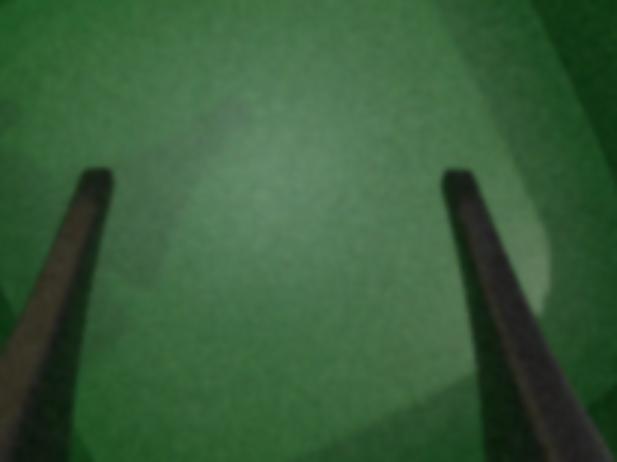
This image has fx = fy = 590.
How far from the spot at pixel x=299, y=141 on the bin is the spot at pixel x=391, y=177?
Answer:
Approximately 3.1 centimeters.
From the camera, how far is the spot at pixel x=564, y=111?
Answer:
Looks like 18.4 centimeters.
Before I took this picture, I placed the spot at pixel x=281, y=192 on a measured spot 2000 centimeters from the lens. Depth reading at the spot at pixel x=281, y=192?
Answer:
That 2000 centimeters doesn't fit this picture. I'd estimate 18 centimeters.
